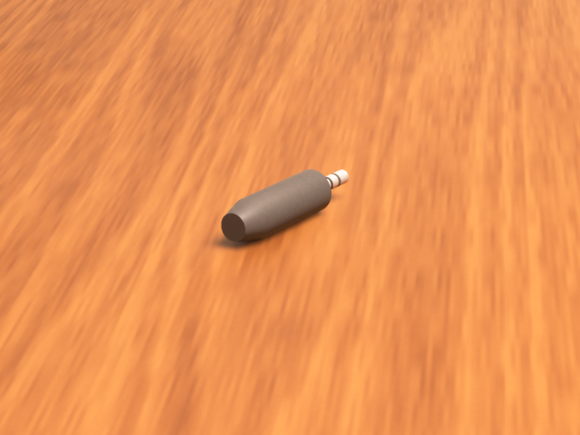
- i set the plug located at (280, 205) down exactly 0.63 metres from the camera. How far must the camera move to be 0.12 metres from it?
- 0.51 metres.
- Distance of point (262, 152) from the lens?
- 0.721 metres.
